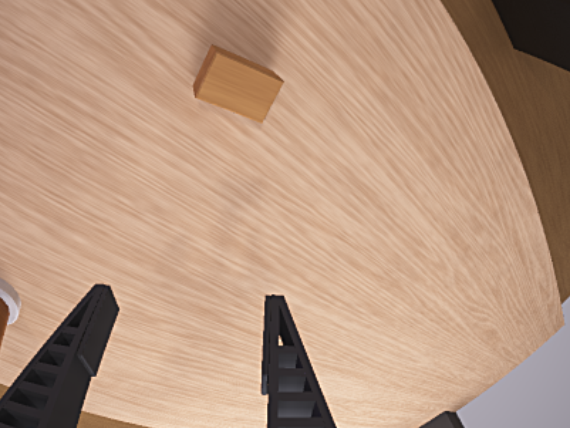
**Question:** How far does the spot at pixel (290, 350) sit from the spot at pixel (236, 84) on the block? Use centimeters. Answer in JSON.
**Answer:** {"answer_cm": 25}

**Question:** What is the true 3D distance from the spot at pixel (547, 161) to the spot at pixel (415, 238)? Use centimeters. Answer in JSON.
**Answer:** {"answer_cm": 191}

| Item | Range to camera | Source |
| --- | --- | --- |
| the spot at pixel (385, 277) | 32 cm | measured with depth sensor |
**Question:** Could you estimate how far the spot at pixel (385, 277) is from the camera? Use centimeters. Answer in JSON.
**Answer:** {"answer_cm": 32}

